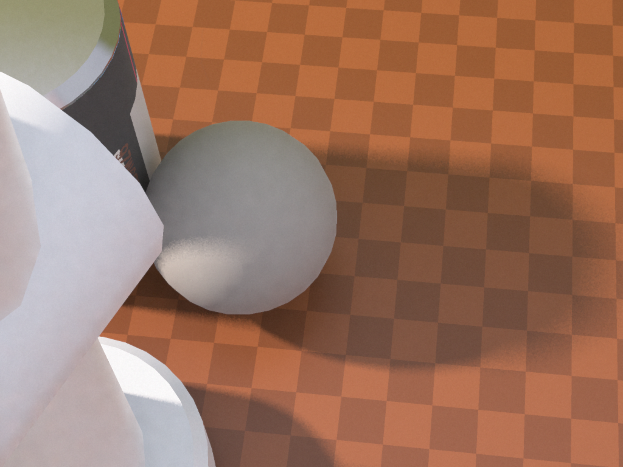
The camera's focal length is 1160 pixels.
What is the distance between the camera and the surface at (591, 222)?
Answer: Roughly 432 millimeters.
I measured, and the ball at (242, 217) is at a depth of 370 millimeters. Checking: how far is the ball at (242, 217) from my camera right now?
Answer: It's 370 millimeters, as stated.
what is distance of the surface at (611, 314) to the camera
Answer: The camera is 418 millimeters from the surface at (611, 314).
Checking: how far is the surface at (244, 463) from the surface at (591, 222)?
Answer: It comes to 158 millimeters.
